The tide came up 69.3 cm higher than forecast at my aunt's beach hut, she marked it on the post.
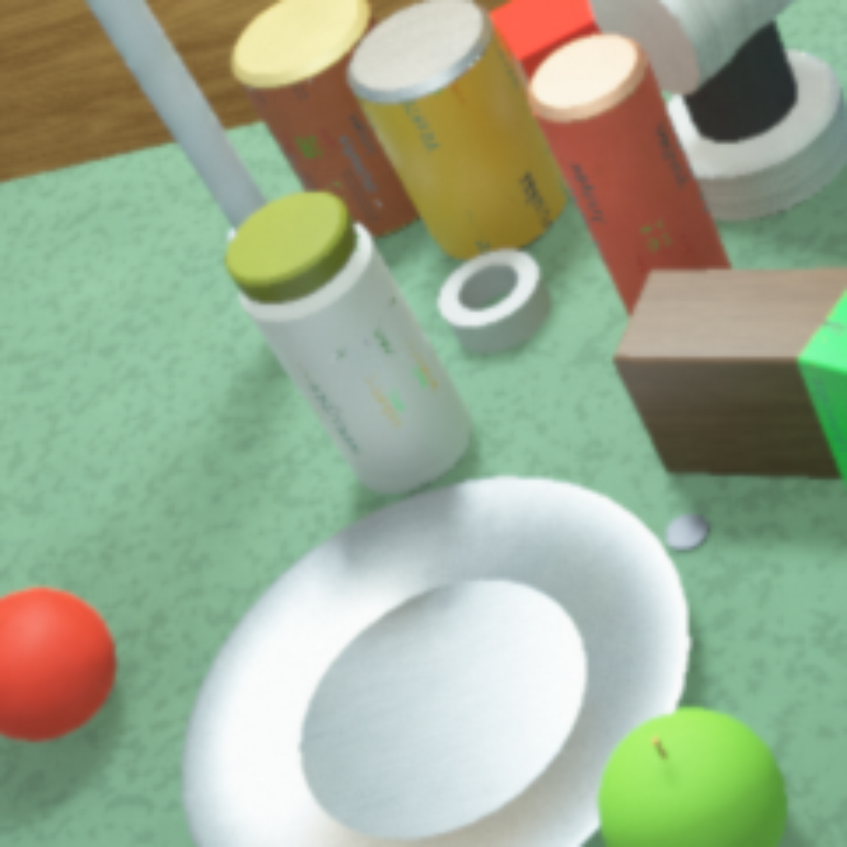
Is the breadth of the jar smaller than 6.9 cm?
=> Yes.
